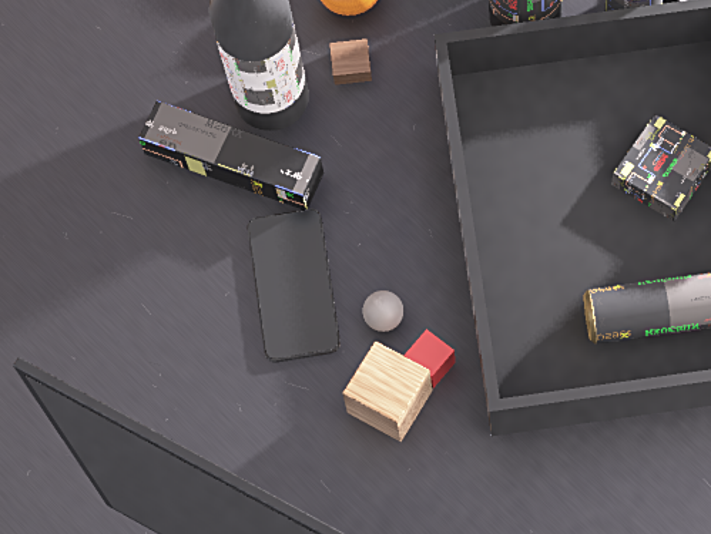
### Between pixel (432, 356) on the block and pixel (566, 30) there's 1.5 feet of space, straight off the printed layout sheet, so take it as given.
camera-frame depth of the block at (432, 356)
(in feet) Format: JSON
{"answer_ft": 8.6}

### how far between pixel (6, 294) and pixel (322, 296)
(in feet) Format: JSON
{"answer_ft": 1.3}

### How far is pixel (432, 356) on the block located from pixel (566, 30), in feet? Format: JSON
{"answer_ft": 1.5}

